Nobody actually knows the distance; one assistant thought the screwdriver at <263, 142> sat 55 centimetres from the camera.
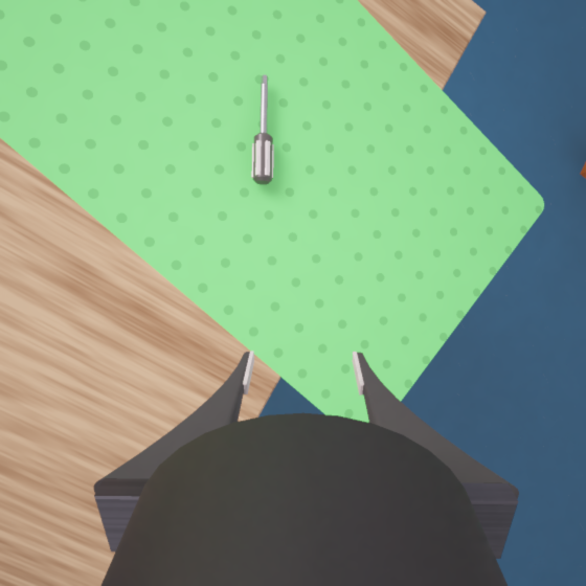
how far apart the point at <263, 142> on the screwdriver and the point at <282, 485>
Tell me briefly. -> It's about 38.4 centimetres.
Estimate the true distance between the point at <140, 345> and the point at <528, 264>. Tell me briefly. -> It comes to 130 centimetres.
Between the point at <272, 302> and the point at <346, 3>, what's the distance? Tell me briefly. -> My estimate is 35.2 centimetres.
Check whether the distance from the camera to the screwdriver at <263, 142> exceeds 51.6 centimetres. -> Nope
